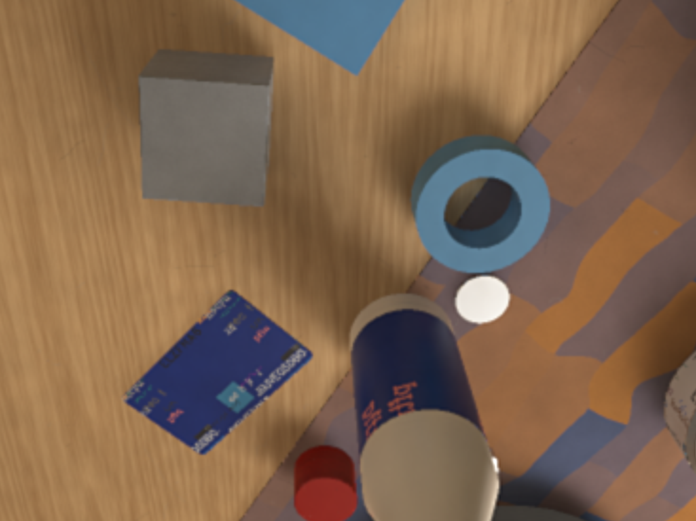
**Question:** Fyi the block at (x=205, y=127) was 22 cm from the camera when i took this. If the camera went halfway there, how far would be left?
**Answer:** 11 cm.

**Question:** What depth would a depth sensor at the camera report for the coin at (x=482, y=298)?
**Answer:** 28 cm.

